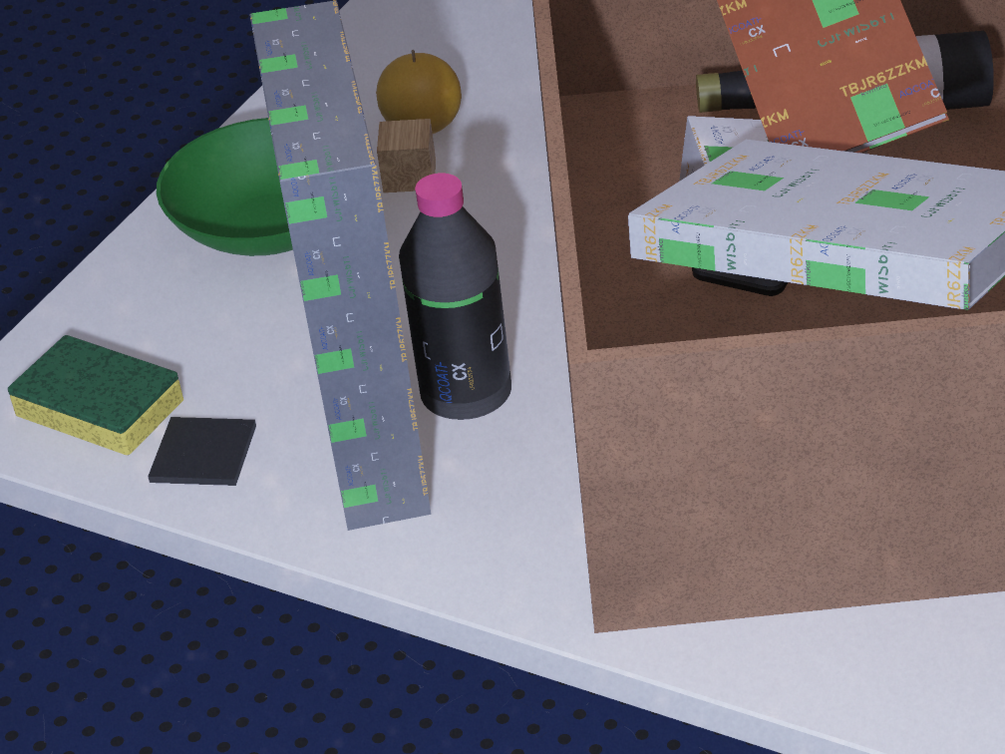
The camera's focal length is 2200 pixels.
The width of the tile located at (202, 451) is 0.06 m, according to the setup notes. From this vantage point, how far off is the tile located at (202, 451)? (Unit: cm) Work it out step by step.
Actual size = 6.0 cm (your figure)
Opposite edges: (158, 449), (246, 452)
Size in the image = sqrt((246 - 158)^2 + (452 - 449)^2) = 88 px
Distance = focal length * actual size / size in the image = 2200 * 6.0 / 88 = 150.0 cm
